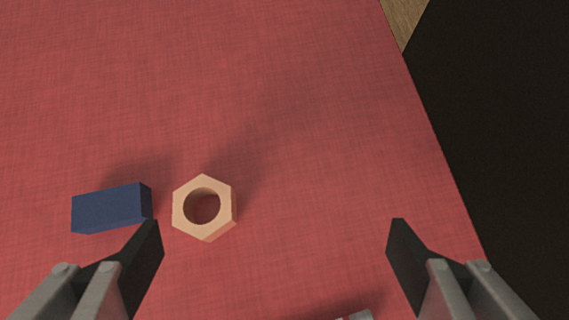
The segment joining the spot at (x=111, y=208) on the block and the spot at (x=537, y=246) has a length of 71 centimeters.
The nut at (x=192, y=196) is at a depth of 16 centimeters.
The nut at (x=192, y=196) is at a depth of 16 centimeters.
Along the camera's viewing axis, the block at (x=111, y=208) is 15 centimeters out.
